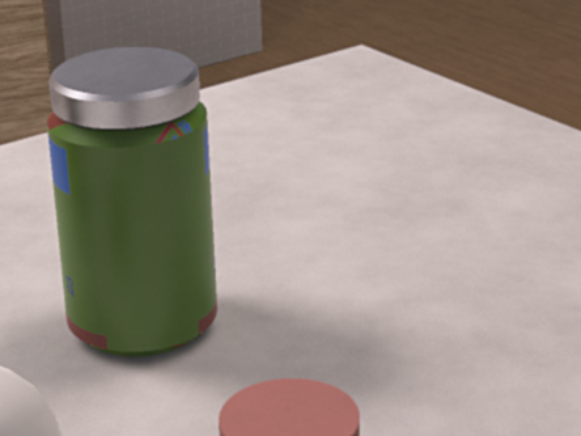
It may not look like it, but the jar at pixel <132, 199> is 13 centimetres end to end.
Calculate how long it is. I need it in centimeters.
13

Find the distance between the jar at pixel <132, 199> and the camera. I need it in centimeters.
58

